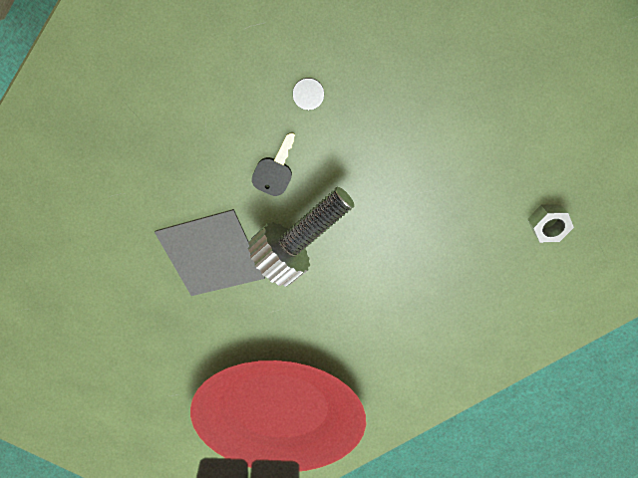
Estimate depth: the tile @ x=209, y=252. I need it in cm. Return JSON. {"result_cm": 39.1}
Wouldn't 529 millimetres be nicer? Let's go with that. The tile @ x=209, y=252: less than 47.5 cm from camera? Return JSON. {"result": true}
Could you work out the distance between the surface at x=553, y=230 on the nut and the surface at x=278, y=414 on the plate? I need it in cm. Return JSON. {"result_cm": 32.7}
